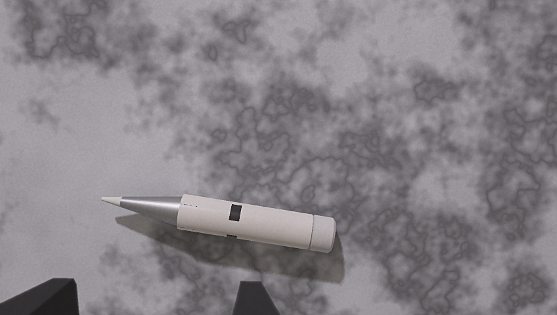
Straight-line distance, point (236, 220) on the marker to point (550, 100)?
Around 13 cm.
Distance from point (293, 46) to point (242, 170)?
Around 5 cm.
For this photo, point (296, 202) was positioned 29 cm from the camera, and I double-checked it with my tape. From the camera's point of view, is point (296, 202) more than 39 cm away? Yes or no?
No.
